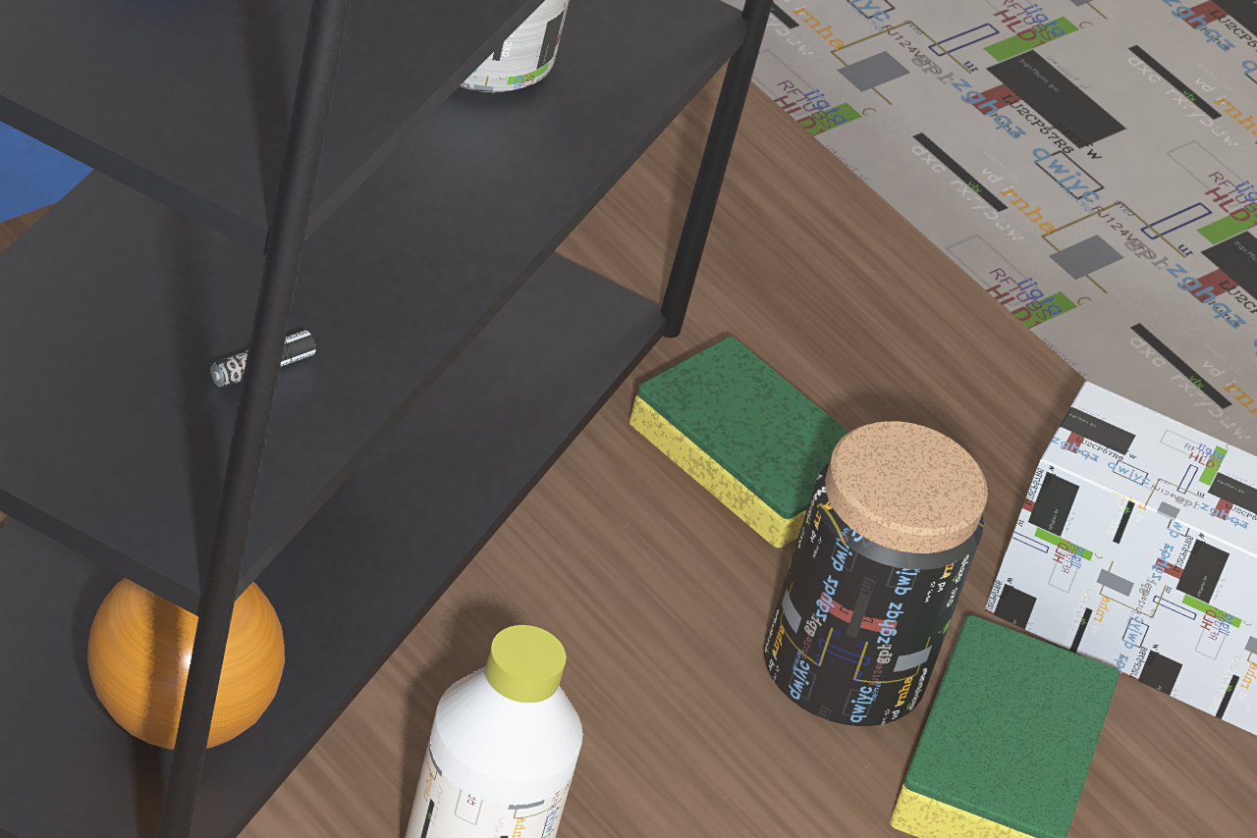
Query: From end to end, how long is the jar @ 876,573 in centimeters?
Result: 14 centimeters
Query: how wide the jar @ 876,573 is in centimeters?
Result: 7 centimeters
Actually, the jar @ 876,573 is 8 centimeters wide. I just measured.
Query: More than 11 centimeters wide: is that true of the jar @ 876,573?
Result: Nope
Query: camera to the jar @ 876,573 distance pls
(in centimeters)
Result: 191 centimeters
